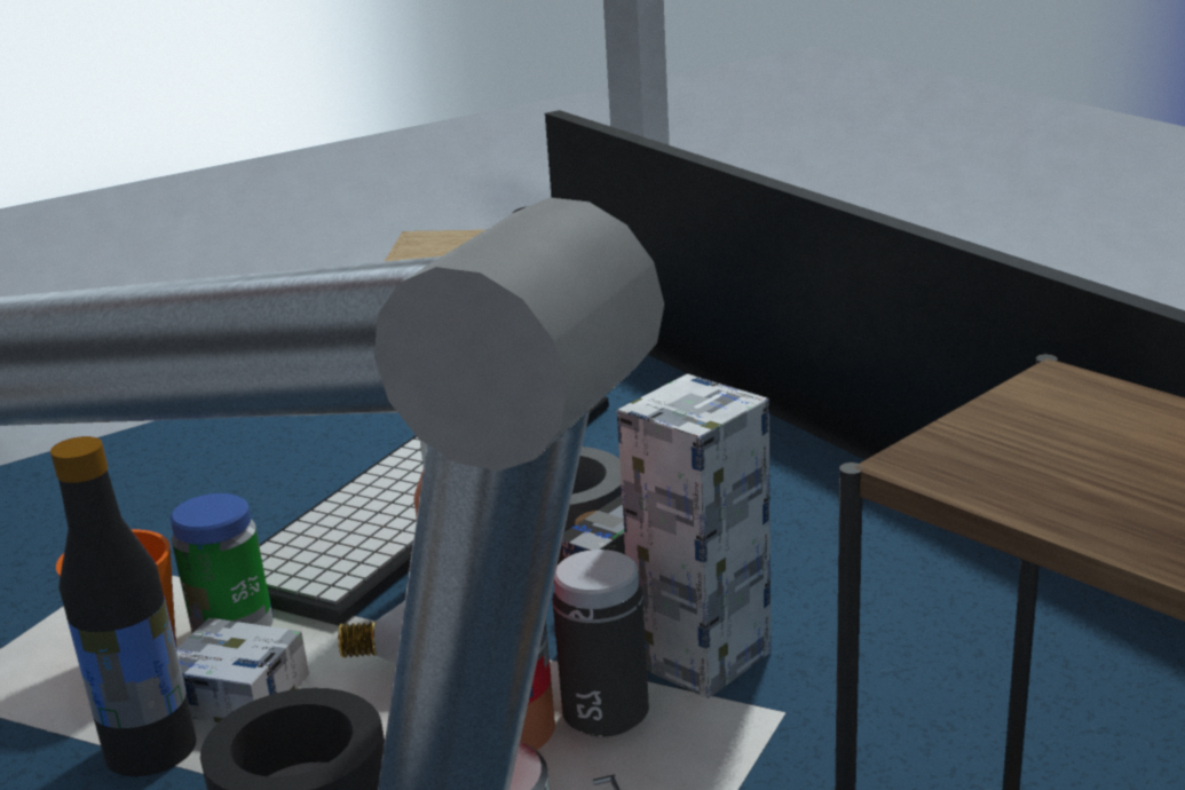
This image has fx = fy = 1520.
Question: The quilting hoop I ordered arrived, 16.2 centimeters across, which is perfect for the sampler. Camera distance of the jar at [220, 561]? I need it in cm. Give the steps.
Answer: Real size ≈ 9.4 cm
Opposite edges: (206, 494), (229, 619)
Size in the image = sqrt((229 - 206)^2 + (619 - 494)^2) = 127 px
Distance = focal length * real size / size in the image = 1520 * 9.4 / 127 = 112.5 cm
